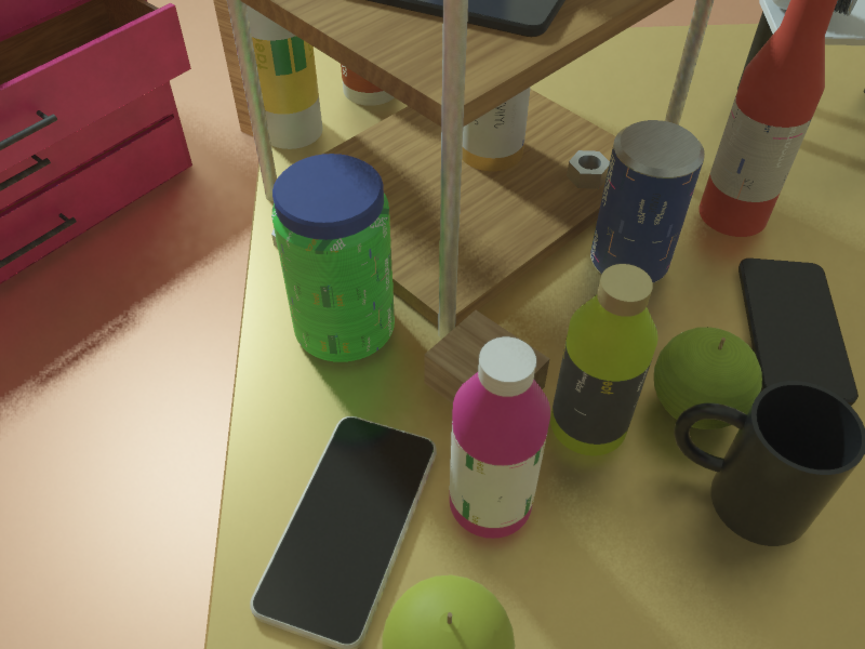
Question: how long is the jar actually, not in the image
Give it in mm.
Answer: Roughly 153 millimeters.

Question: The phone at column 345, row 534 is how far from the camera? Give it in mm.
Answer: Roughly 524 millimeters.

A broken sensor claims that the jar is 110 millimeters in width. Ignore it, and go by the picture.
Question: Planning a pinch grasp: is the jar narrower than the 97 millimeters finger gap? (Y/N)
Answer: Y

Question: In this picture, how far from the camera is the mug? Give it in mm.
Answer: Estimated at 484 millimeters.

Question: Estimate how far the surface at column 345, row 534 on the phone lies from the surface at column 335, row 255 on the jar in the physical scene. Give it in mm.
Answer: Looks like 179 millimeters.

